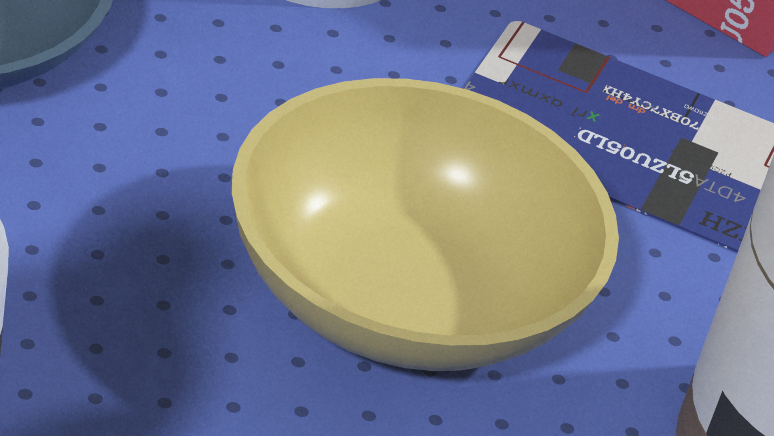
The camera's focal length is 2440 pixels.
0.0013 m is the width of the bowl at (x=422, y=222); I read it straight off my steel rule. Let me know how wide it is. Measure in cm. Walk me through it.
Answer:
0.0013 m can't be right, so I'll go by the picture.
Distance from the camera ≈ 55.0 cm
Edges: (232, 180), (611, 270)
Apparent span = sqrt((611 - 232)^2 + (270 - 180)^2) = 390 px
True span = distance from the camera * apparent span / focal length = 55.0 * 390 / 2440 = 8.8 cm
